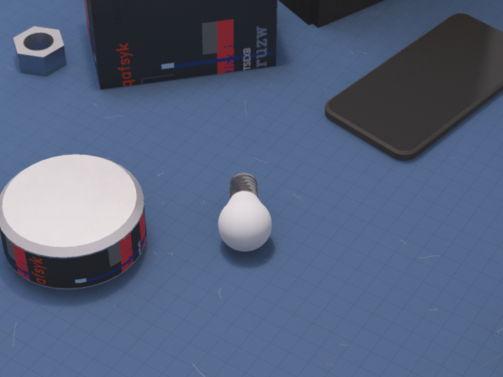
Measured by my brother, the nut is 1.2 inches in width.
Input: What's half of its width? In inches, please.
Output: 0.6
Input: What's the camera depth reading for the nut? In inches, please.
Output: 30.5
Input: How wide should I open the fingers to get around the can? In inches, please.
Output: 3.1
